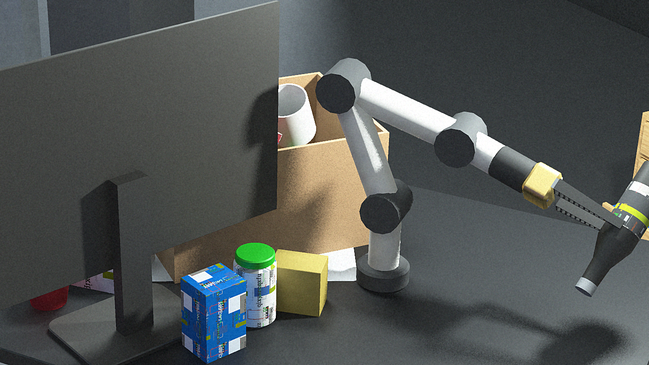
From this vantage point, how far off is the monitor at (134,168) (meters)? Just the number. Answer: 1.99
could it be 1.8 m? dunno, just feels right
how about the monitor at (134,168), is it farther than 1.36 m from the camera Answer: Yes
